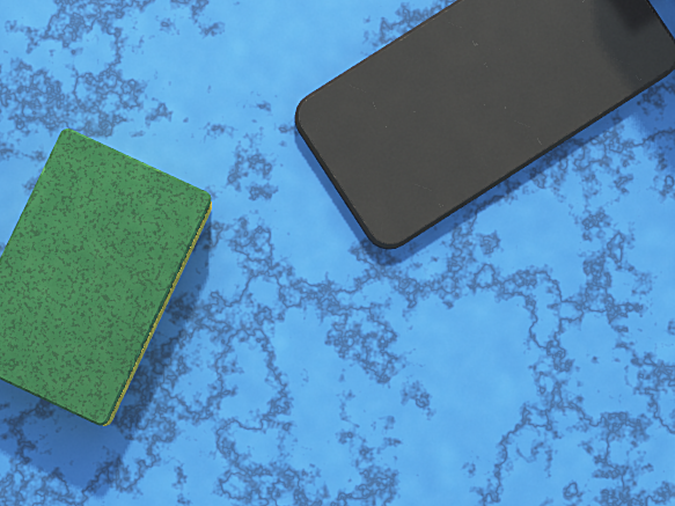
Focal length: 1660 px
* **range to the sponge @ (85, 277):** 69.7 centimetres.
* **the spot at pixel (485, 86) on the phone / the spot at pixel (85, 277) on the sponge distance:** 19.4 centimetres.
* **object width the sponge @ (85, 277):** 7.2 centimetres.
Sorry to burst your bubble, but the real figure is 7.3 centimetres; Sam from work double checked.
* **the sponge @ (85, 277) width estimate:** 7.3 centimetres.
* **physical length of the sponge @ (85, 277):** 11 centimetres.
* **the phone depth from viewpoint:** 73.6 centimetres.
